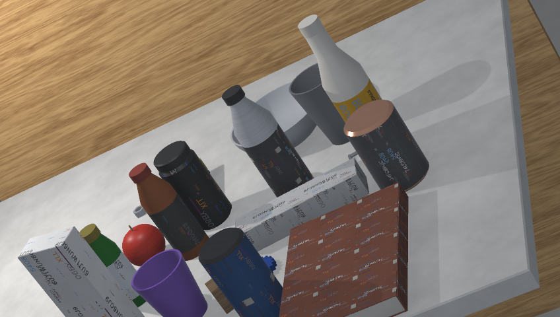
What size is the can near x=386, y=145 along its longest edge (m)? I'd put the can near x=386, y=145 at 0.13 m.
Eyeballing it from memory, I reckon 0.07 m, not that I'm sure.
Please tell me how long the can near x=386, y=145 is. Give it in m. About 0.13 m.
